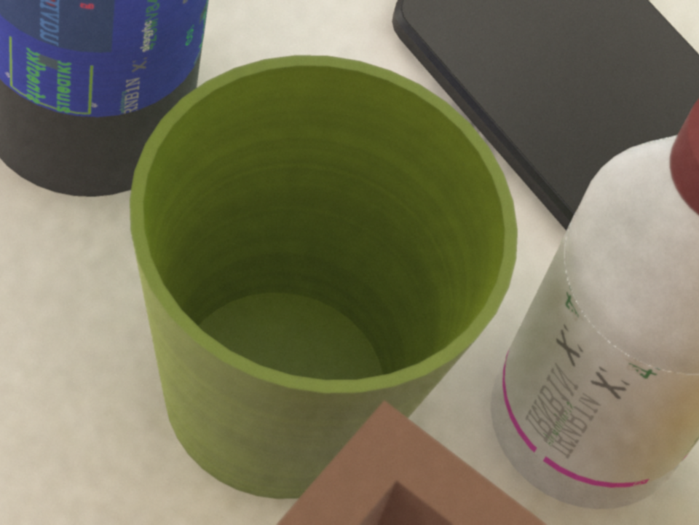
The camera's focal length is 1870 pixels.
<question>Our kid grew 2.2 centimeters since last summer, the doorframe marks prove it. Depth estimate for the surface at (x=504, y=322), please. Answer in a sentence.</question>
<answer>The surface at (x=504, y=322) sits about 51.7 centimeters away.</answer>
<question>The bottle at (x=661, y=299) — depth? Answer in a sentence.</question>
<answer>I'd say 40.7 centimeters.</answer>
